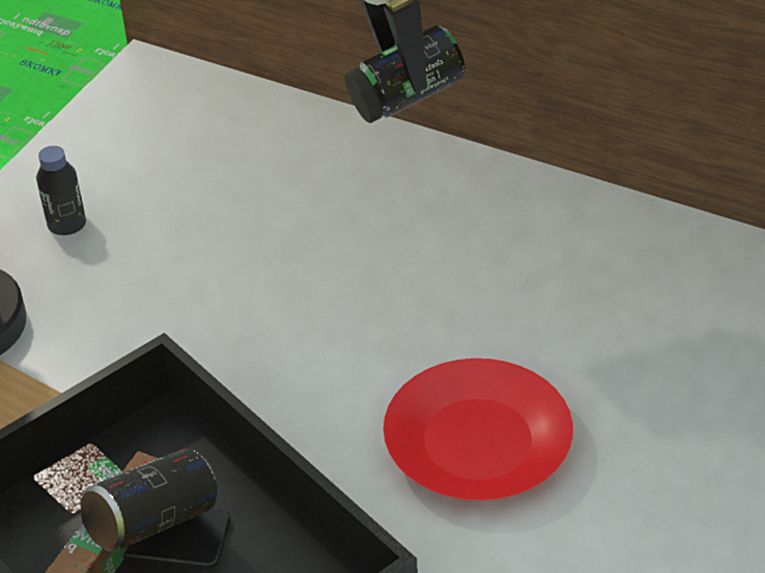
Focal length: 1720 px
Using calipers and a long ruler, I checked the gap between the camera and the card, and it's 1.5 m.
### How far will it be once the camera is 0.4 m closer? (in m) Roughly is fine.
1.1 m

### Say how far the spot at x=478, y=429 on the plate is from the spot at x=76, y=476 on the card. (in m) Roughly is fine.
~0.4 m

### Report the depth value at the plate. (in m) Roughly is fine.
~1.6 m

